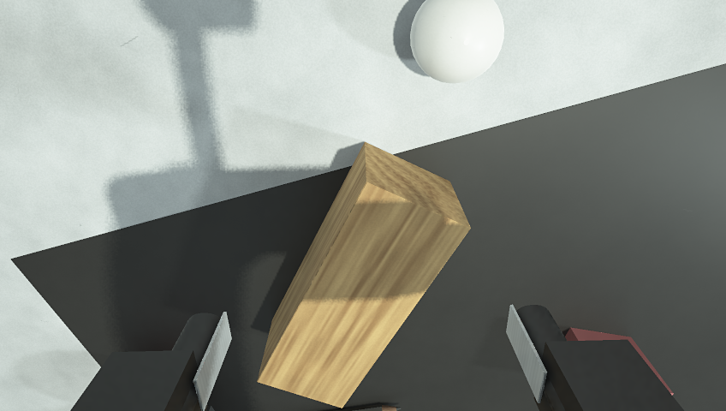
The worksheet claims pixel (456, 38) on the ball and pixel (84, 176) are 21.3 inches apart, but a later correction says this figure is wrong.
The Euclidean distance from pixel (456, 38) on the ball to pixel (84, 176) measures 8.3 inches.
